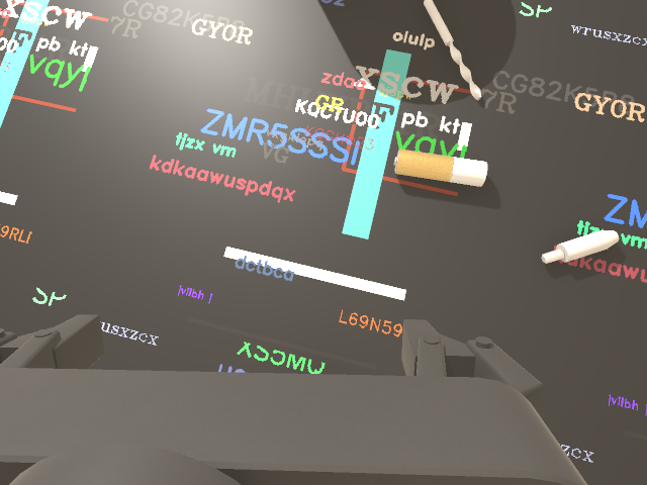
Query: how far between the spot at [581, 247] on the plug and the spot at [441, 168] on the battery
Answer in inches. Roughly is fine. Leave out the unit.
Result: 3
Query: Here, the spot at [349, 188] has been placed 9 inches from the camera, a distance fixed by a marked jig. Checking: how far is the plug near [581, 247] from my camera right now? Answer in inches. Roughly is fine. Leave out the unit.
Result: 8
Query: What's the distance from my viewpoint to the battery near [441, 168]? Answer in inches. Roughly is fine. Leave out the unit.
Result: 8
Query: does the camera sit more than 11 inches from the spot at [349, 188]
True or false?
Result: false
